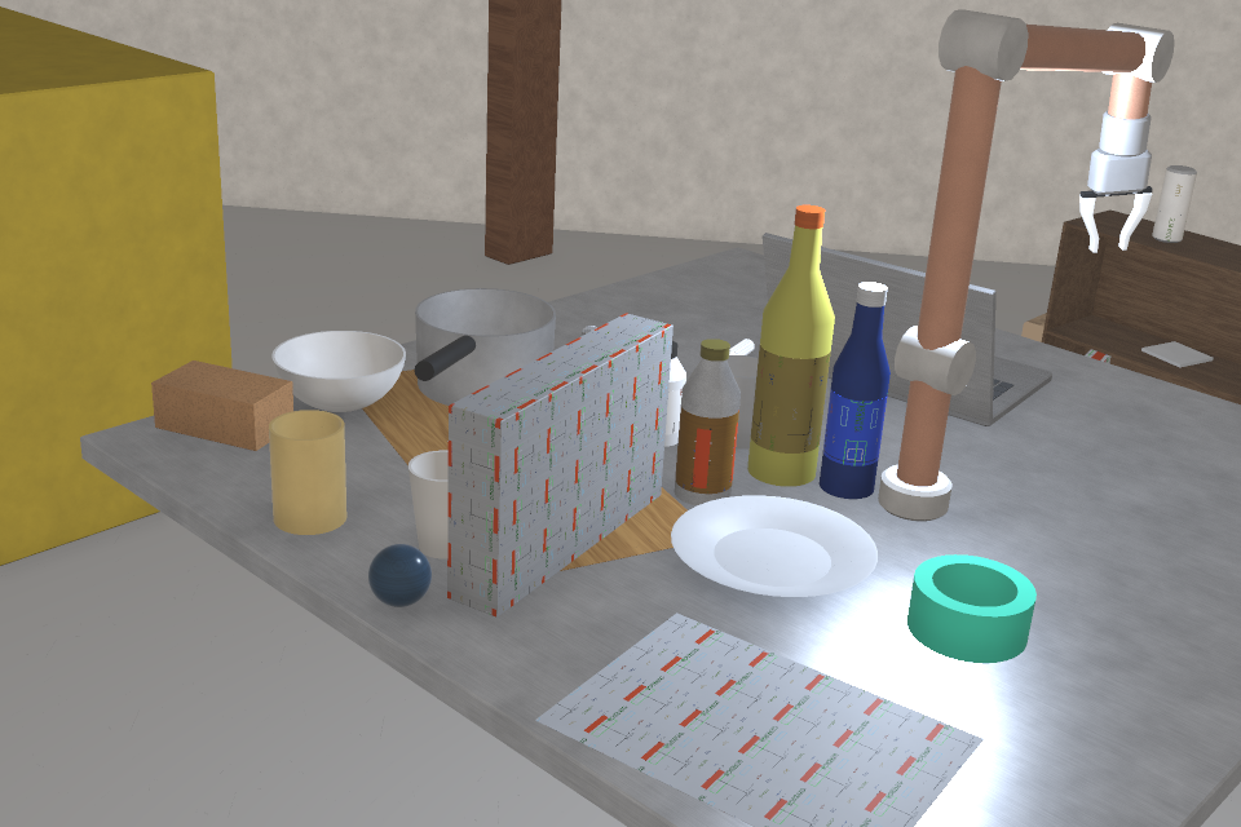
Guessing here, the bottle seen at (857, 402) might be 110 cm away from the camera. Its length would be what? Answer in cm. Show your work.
Distance ≈ 149.8 cm
Endpoints: (845, 498), (873, 281)
Apparent span = √((873 - 845)² + (498 - 281)²) = 219 px
Focal length ≈ 1430 px
Physical span = distance × apparent span / focal length = 149.8 × 219 / 1430 = 22.9 cm
